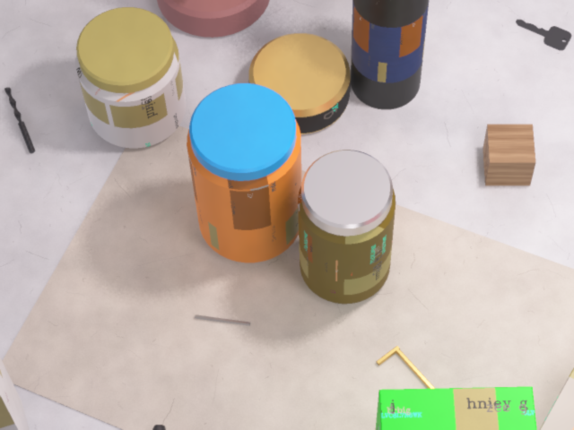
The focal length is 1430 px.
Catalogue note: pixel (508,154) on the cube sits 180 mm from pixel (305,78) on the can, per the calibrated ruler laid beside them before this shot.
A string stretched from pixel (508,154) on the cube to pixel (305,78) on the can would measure 180 mm.
